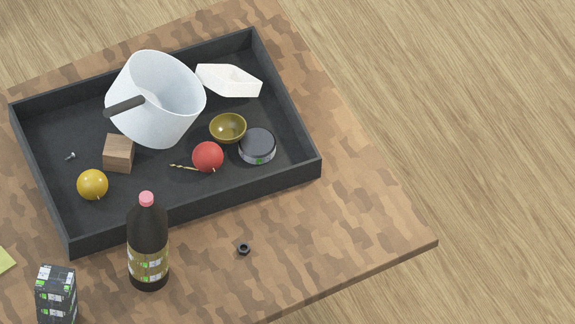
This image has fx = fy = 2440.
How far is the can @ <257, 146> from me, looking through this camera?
18 feet

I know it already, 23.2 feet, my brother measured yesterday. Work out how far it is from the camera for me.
23.2 feet

